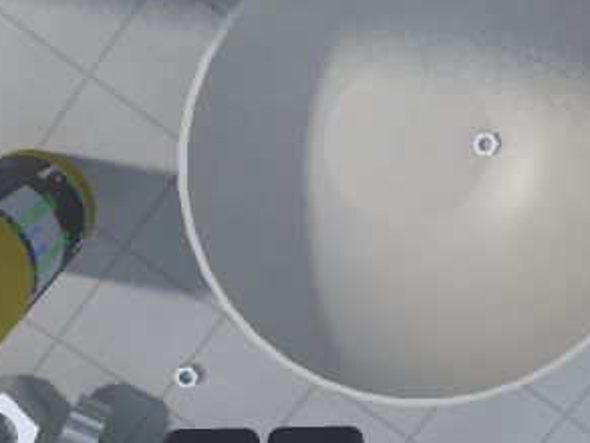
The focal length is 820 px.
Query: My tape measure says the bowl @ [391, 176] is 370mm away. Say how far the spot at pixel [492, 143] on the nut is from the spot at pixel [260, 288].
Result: 122mm
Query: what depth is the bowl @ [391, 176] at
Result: 370mm
